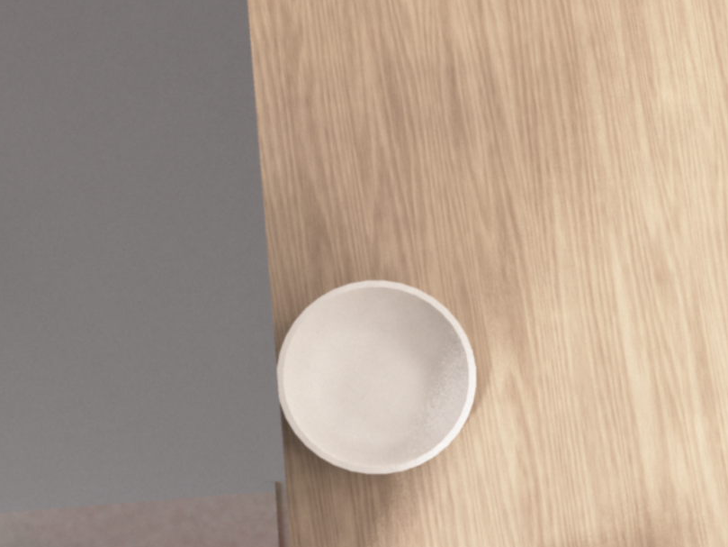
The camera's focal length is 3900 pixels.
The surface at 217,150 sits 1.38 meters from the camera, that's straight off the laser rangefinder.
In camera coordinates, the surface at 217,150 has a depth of 1.38 meters.
